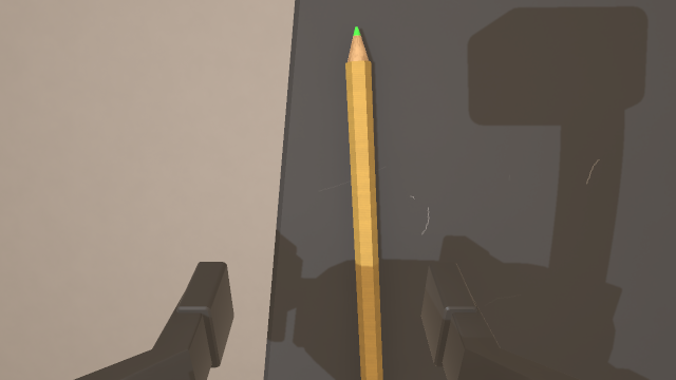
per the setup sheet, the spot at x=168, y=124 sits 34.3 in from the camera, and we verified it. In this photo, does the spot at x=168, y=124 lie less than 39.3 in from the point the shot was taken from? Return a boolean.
true
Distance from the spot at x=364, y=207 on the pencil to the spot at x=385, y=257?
0.7 in
